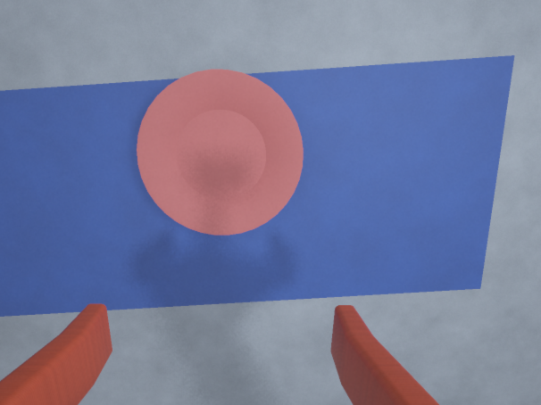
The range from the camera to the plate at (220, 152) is 325 mm.
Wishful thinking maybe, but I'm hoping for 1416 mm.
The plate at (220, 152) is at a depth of 325 mm.
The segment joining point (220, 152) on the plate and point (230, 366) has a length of 249 mm.
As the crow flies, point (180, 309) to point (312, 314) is 145 mm.
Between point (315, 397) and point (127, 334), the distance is 234 mm.
